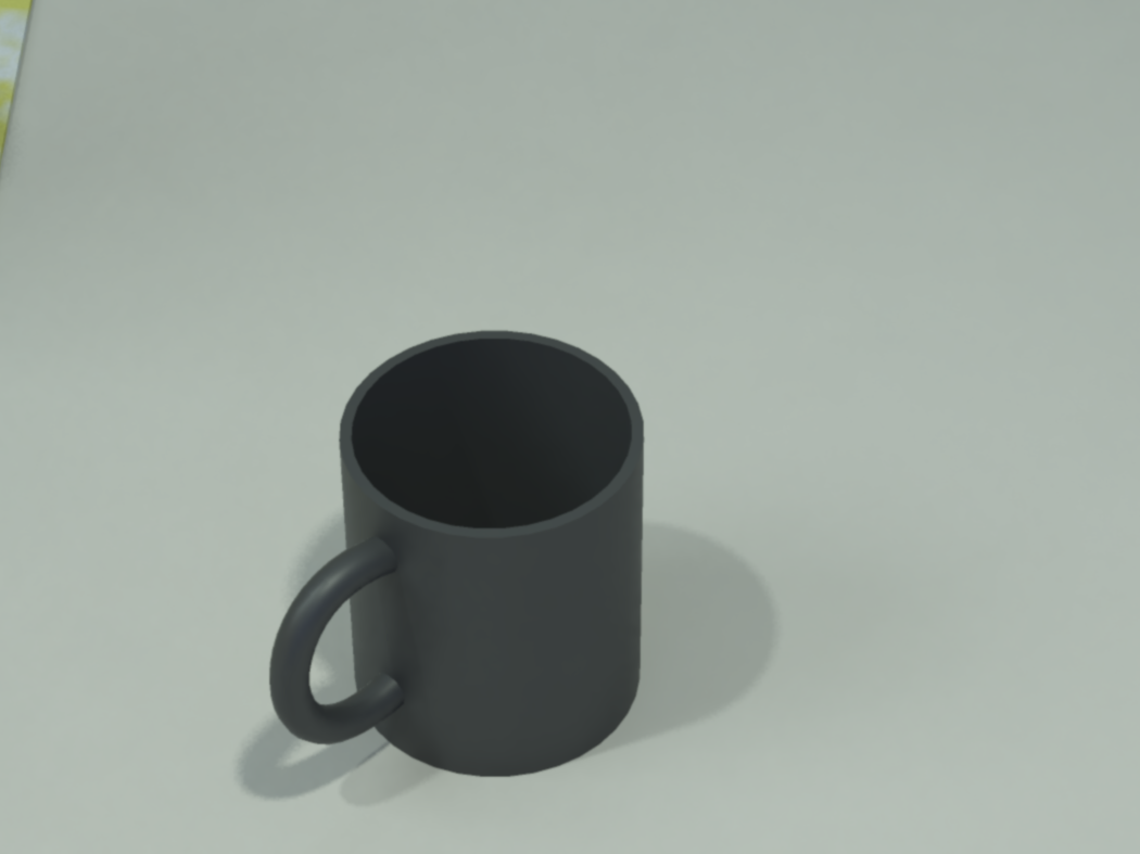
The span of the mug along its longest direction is 11.3cm.
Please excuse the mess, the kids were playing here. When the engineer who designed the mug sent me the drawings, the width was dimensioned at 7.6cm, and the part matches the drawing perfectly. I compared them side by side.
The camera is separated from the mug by 82cm.
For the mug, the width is 7.6cm.
